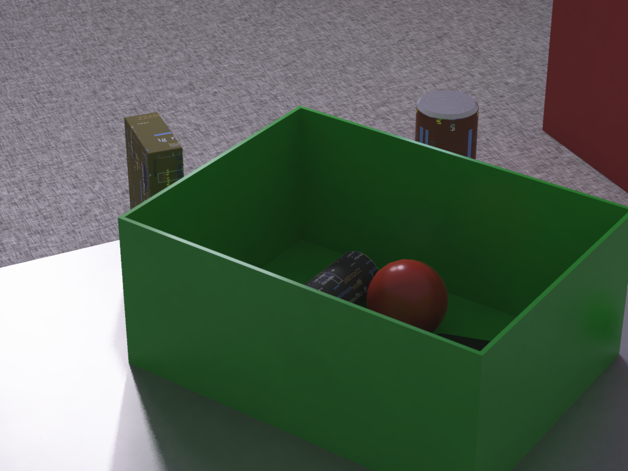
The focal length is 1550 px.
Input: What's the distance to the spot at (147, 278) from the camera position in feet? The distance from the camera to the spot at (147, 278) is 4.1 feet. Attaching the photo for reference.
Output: 4.1 feet.
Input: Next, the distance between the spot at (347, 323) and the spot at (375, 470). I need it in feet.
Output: Approx. 0.4 feet.
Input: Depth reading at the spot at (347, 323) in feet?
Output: Approx. 3.7 feet.
